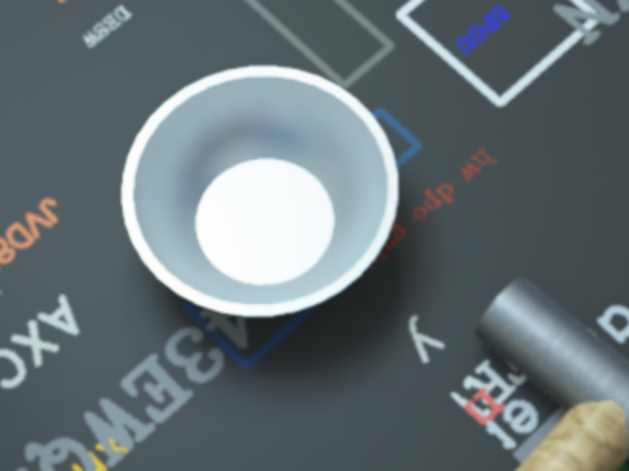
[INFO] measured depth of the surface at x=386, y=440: 563 mm
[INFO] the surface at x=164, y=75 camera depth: 625 mm
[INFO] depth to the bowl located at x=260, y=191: 599 mm
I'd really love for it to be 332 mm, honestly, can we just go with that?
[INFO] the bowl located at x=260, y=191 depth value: 599 mm
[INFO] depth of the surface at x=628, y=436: 538 mm
